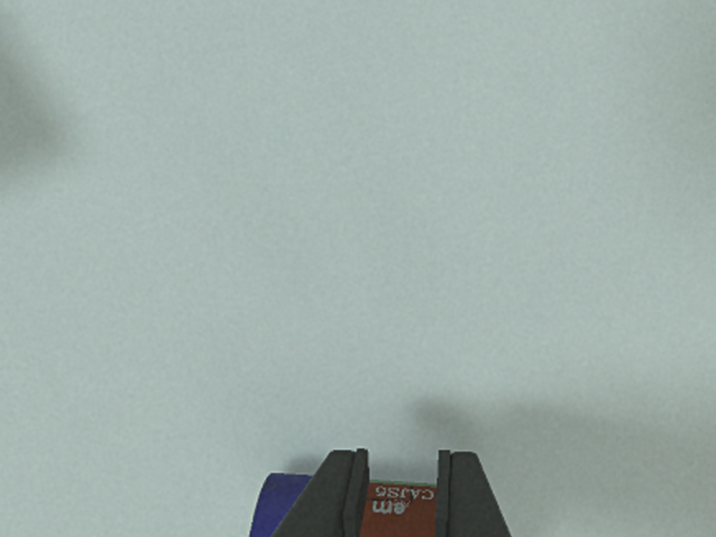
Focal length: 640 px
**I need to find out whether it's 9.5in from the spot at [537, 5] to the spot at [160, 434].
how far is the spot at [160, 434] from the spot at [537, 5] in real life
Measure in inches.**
4.9

